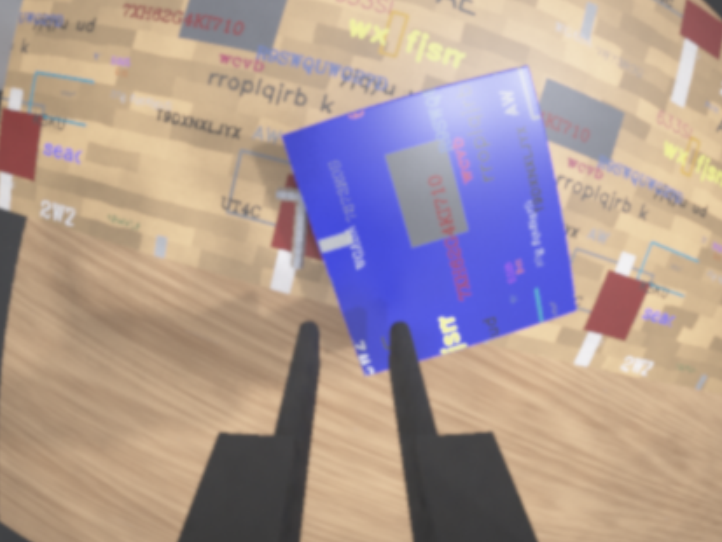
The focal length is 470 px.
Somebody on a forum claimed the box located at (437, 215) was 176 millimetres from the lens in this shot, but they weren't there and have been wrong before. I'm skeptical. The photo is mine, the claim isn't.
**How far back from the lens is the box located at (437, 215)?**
Looks like 179 millimetres.

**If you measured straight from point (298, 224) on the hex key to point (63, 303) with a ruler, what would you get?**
My estimate is 152 millimetres.

